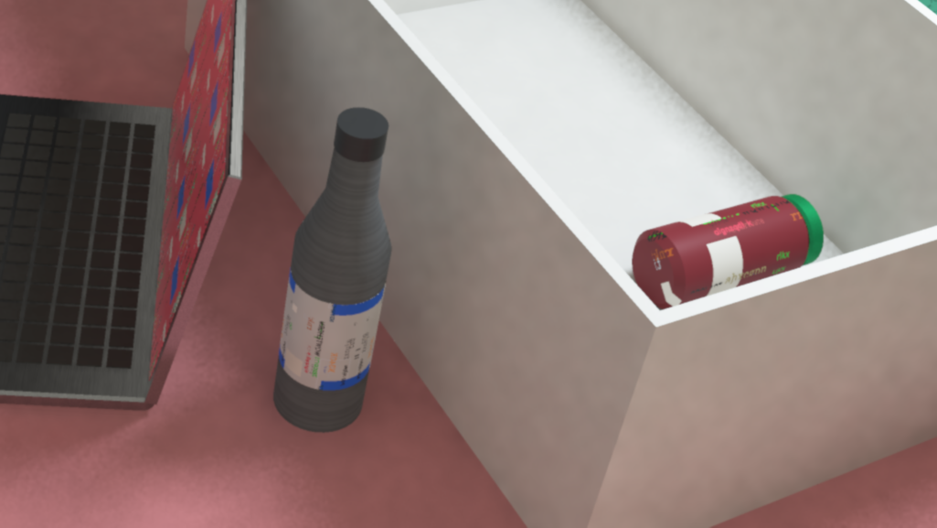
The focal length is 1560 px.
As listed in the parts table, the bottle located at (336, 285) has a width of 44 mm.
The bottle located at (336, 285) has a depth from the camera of 716 mm.
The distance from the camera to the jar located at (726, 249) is 874 mm.
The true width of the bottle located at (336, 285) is 44 mm.
